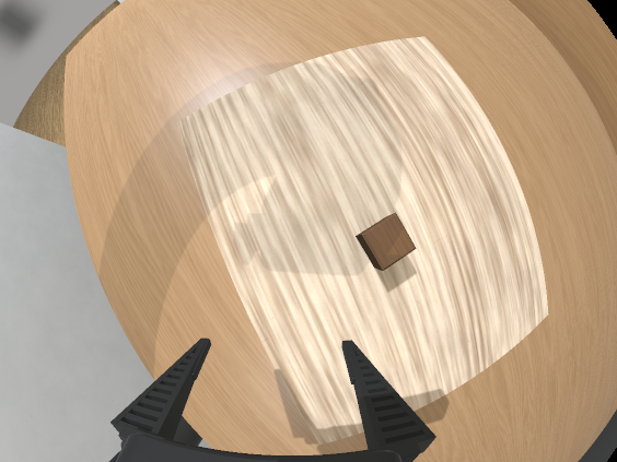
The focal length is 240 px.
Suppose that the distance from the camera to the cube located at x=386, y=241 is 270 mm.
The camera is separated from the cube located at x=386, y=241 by 270 mm.
